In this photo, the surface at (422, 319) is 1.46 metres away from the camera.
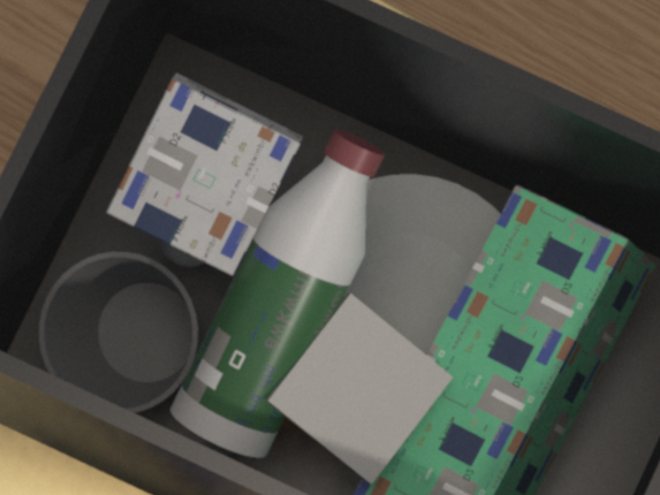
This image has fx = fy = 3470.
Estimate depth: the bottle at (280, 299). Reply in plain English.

That's 1.35 metres.

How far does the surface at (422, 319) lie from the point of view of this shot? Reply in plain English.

1.46 metres.

